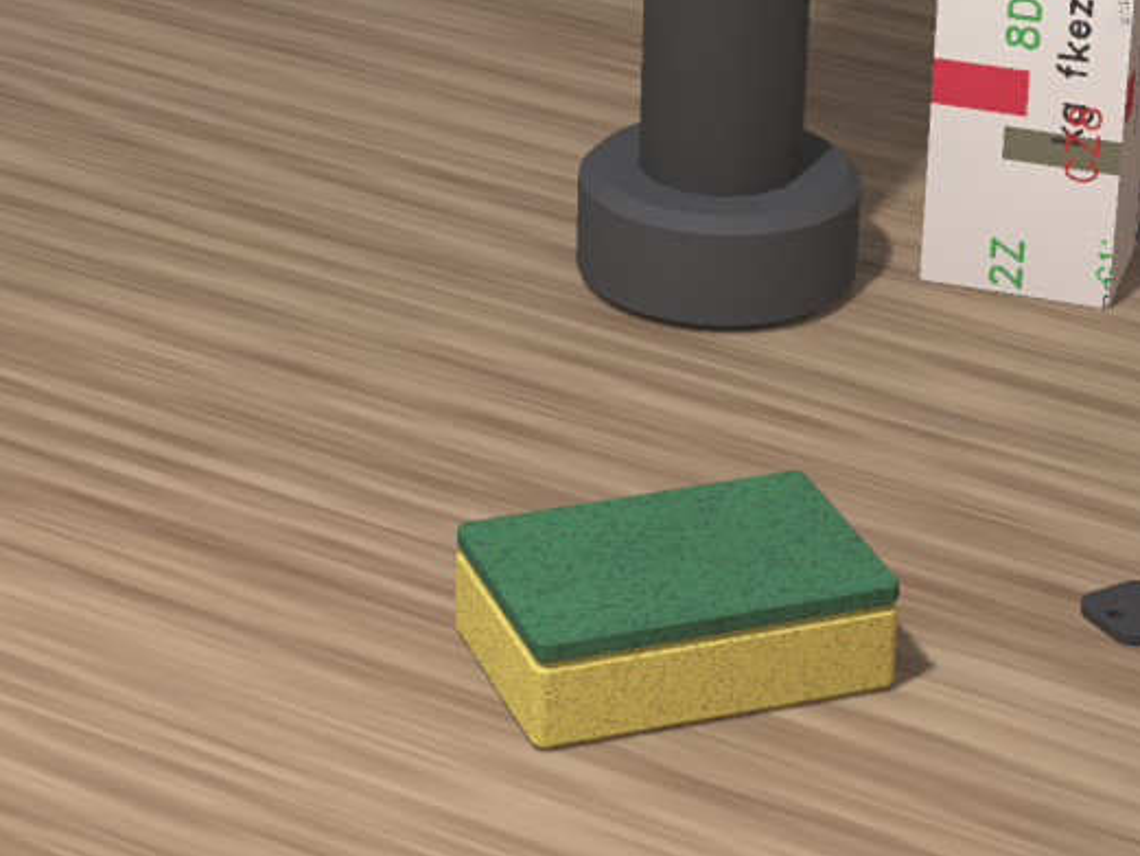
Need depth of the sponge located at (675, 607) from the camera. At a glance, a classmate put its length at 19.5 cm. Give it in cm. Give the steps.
True size ≈ 9.9 cm
Edge pixels: (467, 641), (893, 573)
Apparent size = √((893 − 467)² + (641 − 573)²) = 431 px
Focal length ≈ 3800 px
Distance = focal length × true size ÷ apparent size = 3800 × 9.9 ÷ 431 = 87.3 cm
